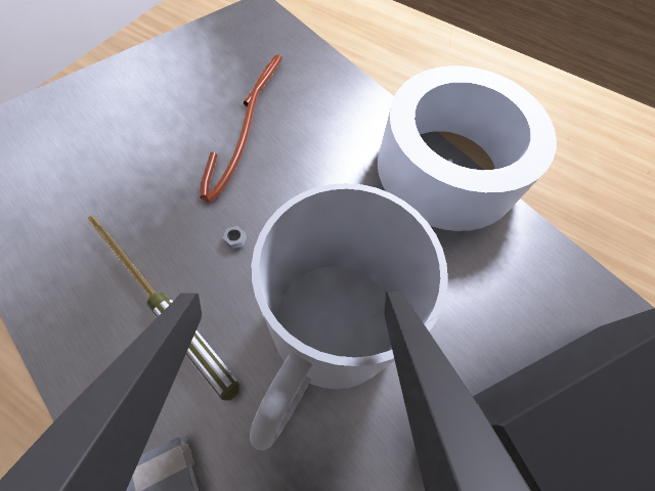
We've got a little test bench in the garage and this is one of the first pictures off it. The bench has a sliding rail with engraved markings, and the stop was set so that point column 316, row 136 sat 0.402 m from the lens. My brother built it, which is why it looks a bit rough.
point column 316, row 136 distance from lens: 0.402 m
